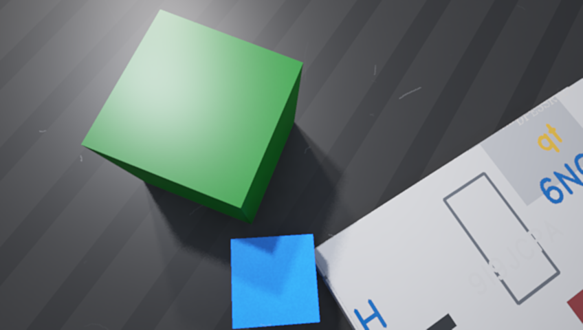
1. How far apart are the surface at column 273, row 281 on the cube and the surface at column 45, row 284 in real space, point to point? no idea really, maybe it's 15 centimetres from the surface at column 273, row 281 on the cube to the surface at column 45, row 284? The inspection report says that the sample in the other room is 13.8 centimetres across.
10.6 centimetres.
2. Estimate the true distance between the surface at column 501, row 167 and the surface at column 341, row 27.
11 centimetres.
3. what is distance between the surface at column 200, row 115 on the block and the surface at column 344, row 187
8.3 centimetres.
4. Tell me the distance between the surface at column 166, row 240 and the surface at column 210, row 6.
12.9 centimetres.
